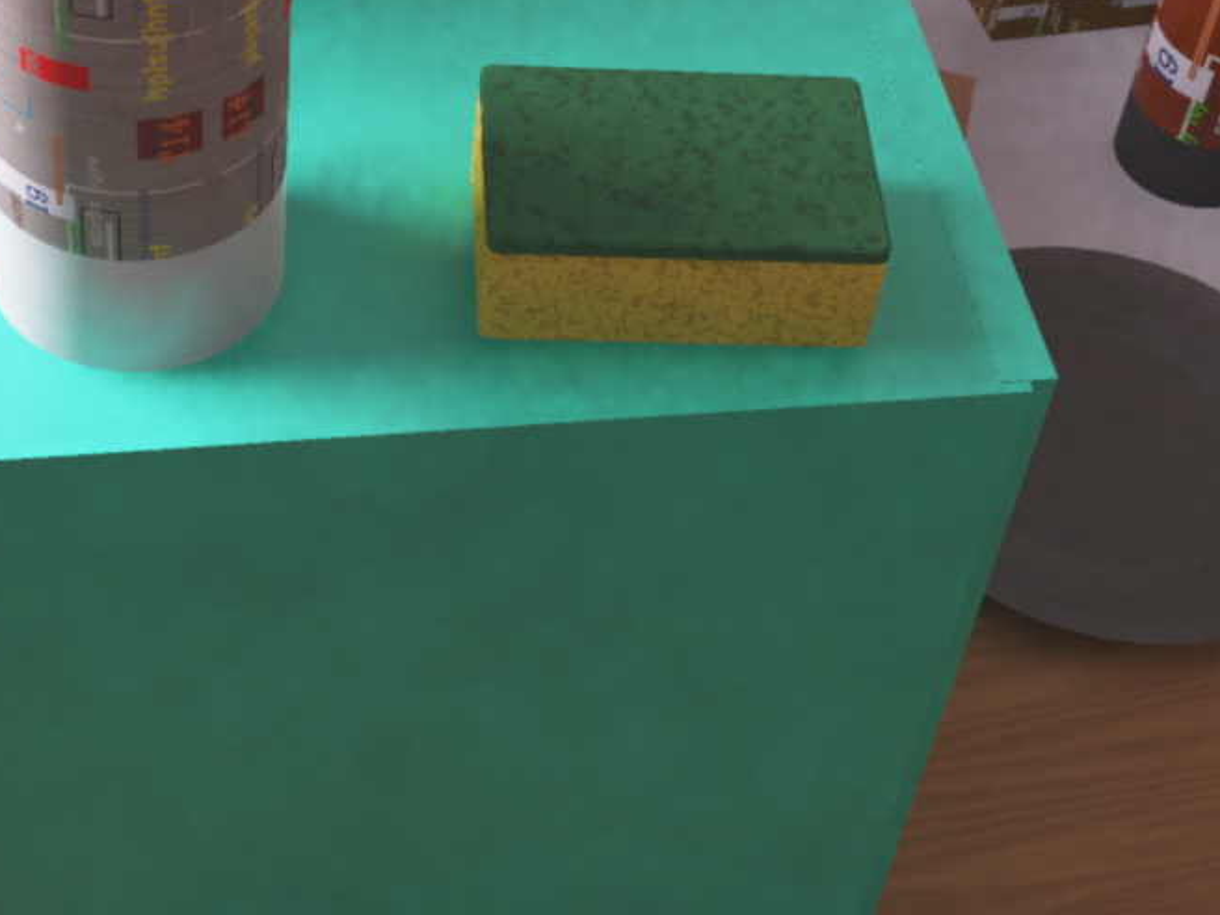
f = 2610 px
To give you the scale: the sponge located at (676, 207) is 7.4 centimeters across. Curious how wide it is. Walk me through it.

Real size = 7.4 cm (as stated)
No estimate is needed, so the answer is 7.4 cm.
